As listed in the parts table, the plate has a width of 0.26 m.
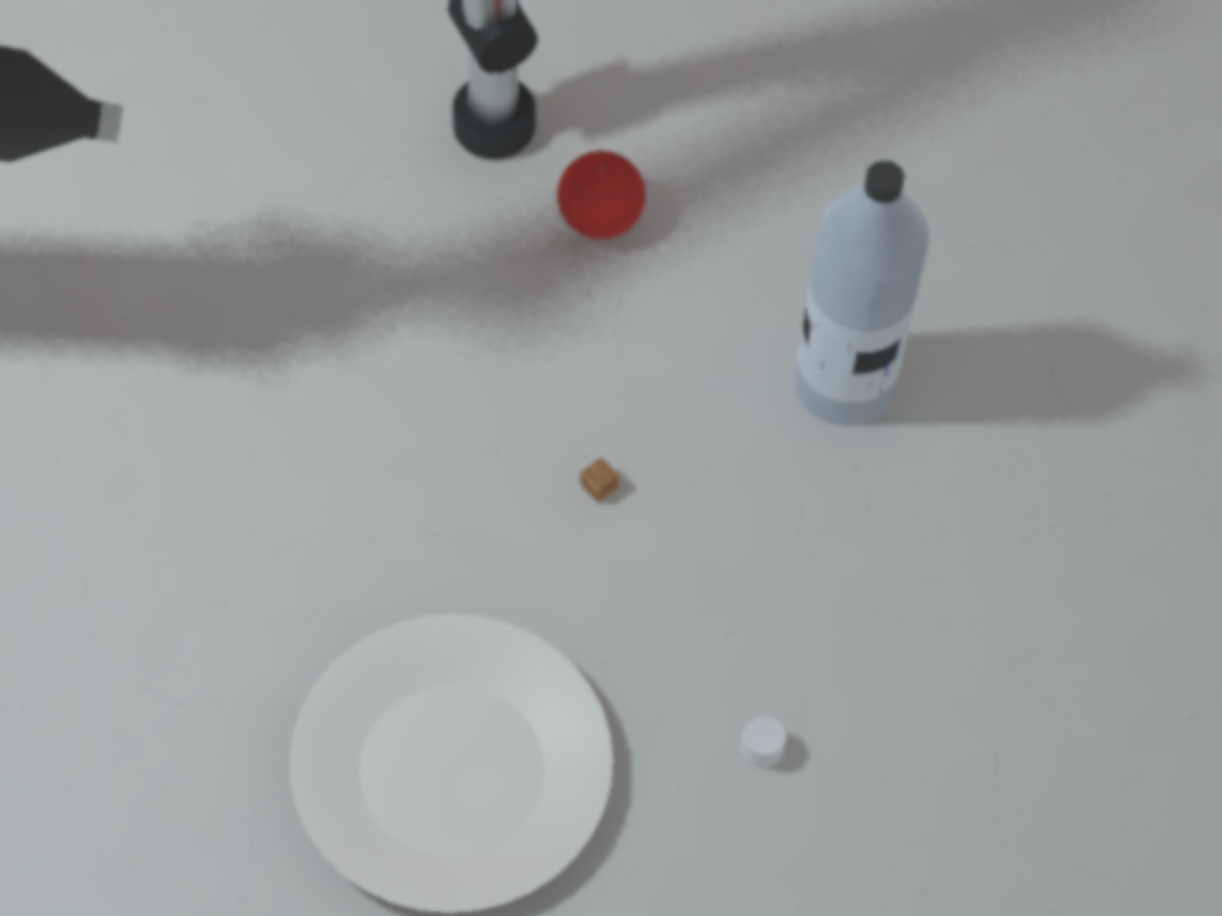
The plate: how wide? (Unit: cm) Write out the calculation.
True size = 26.0 cm, as given
Answer: 26.0 cm
